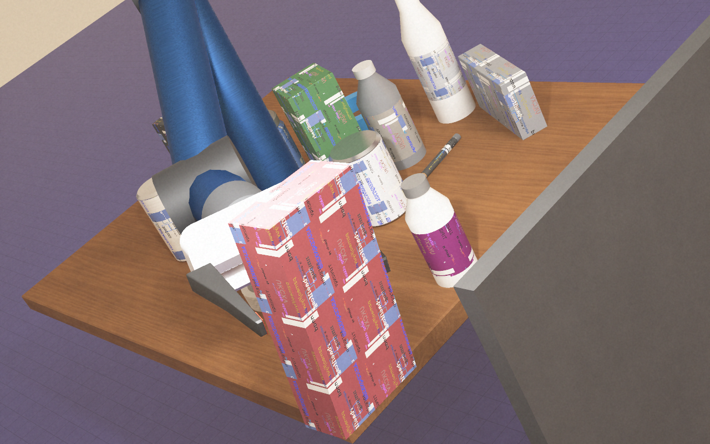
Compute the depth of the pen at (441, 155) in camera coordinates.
roughly 149.5 cm
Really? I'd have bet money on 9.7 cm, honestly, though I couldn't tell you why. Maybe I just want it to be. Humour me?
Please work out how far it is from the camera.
roughly 149.5 cm
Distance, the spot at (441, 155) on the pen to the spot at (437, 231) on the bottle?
roughly 31.4 cm
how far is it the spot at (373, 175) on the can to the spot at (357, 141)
roughly 5.2 cm
